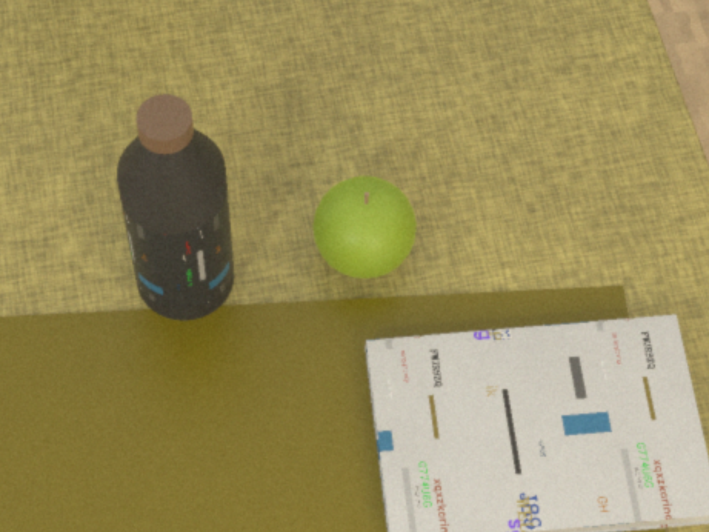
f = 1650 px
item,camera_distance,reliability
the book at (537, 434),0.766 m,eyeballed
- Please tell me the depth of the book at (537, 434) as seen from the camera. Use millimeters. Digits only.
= 969
